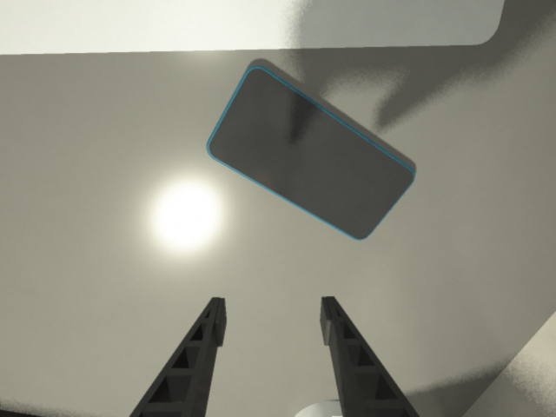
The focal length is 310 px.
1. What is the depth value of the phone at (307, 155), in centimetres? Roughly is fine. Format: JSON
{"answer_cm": 23}
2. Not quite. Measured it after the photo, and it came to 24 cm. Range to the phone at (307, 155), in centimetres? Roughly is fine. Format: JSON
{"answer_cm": 24}
